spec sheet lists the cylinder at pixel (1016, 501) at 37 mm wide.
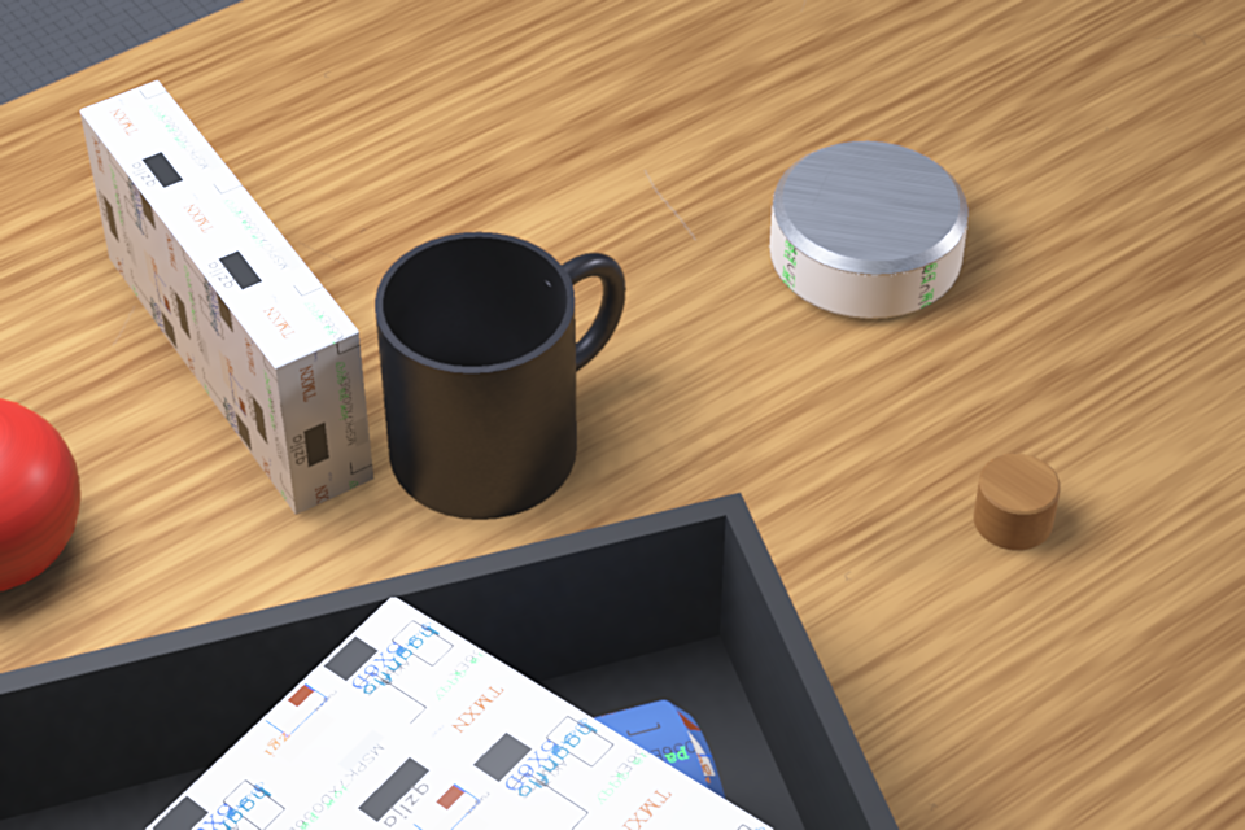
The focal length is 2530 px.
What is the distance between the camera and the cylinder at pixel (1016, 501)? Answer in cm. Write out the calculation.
Actual size ≈ 3.7 cm, as given
Edge pixels: (977, 494), (1056, 509)
Size in the image = √((1056 - 977)² + (509 - 494)²) = 80 px
Depth = focal length × actual size / size in the image = 2530 × 3.7 / 80 = 117.0 cm
